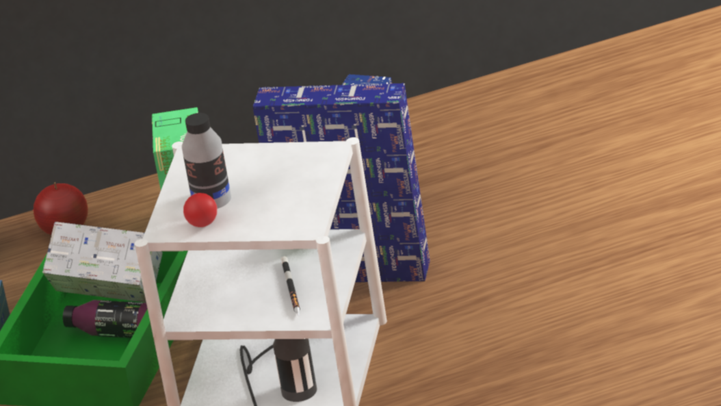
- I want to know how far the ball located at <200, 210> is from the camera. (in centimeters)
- Measured from the camera, the ball located at <200, 210> is 398 cm away.
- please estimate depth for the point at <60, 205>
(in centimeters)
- The distance between the lens and the point at <60, 205> is 452 cm.
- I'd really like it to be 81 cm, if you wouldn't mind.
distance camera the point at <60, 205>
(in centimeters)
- Relative to the camera, the point at <60, 205> sits at a depth of 452 cm.
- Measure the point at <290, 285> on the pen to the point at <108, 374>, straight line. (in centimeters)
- In the real scene, the point at <290, 285> on the pen and the point at <108, 374> are separated by 27 cm, point to point.
